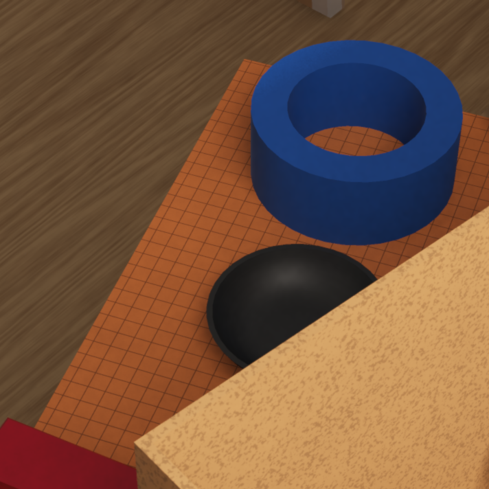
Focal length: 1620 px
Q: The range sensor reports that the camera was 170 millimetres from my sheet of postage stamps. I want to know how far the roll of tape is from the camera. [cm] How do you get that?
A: Real size: about 11.2 cm
Opposite edges: (251, 138), (459, 146)
Size in the image = sqrt((459 - 251)^2 + (146 - 138)^2) = 208 px
Distance from the camera = focal length * real size / size in the image = 1620 * 11.2 / 208 = 87.2 cm
